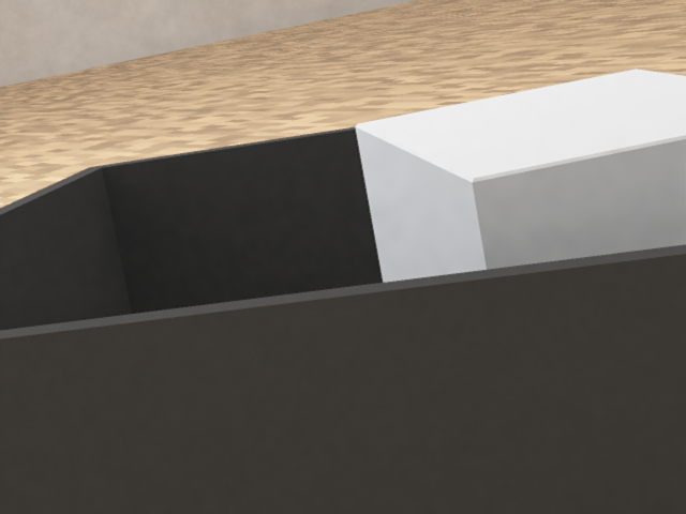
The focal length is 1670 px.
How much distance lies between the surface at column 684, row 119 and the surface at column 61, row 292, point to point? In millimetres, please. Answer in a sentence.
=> I get 276 millimeters.
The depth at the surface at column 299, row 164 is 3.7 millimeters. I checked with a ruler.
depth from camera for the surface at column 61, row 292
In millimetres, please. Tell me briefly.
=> About 611 millimeters.
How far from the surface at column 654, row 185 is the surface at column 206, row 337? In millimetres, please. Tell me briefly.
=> Somewhere around 113 millimeters.
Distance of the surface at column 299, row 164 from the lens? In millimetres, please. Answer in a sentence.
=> 3.7 millimeters can't be right. It looks like about 642 millimeters.
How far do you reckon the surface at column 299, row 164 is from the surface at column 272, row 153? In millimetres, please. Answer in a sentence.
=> They're about 11 millimeters apart.
